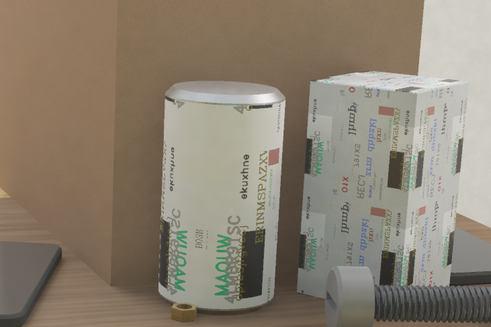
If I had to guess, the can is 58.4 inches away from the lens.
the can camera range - 24.6 inches.
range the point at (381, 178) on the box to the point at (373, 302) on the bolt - 3.2 inches.
